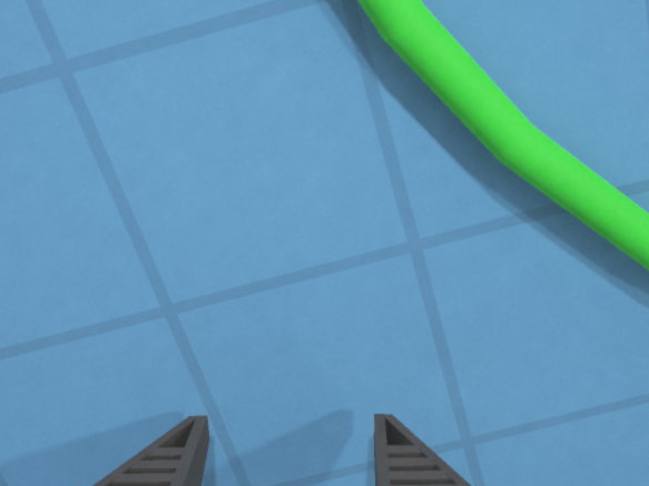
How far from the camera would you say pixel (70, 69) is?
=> 0.112 m.
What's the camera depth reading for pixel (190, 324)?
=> 0.129 m.
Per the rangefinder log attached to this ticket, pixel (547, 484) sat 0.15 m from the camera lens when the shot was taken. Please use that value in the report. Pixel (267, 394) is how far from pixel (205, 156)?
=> 0.044 m.
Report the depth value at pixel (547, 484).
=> 0.15 m.
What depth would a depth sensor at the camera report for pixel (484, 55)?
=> 0.115 m.
